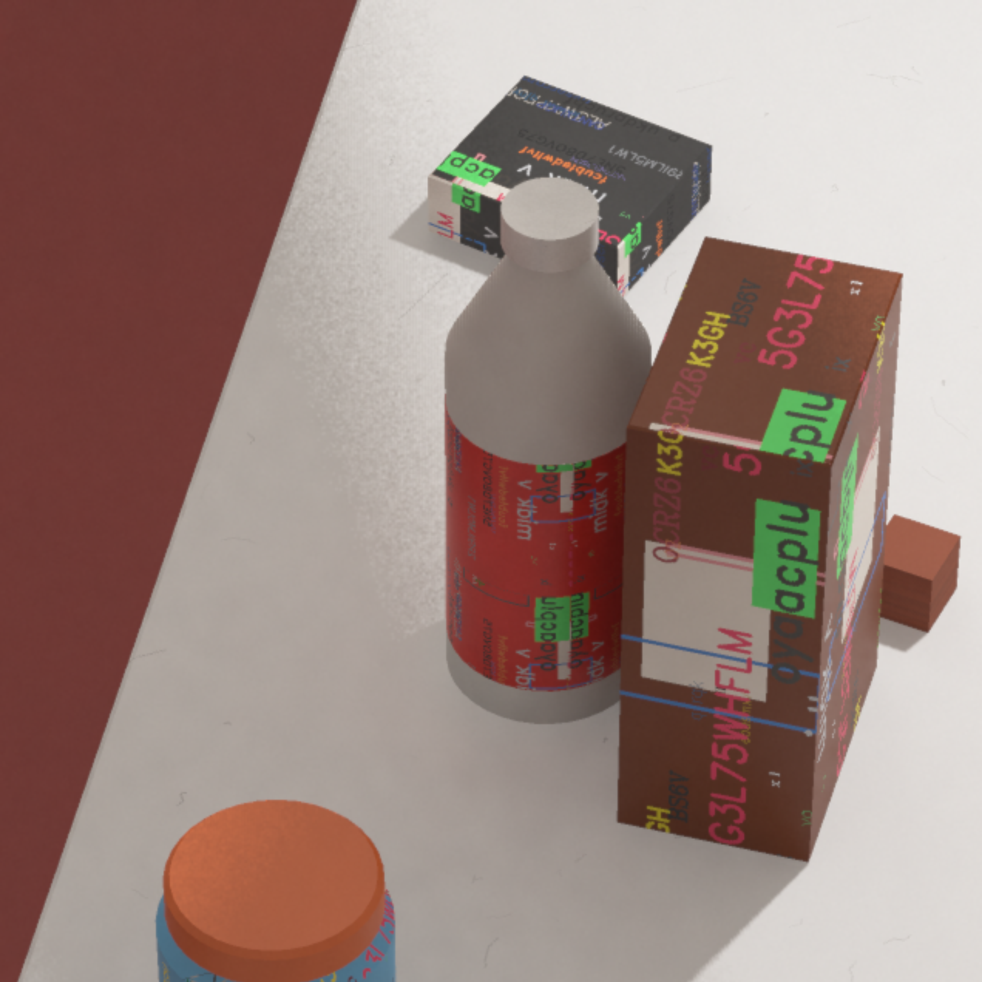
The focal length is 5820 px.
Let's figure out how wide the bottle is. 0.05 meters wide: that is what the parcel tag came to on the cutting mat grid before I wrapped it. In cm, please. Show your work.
Depth ≈ 182.6 cm
Edges: (445, 450), (624, 450)
Size in pixels = 624 − 445 = 179 px
True size = depth × size in pixels / focal length = 182.6 × 179 / 5820 = 5.6 cm
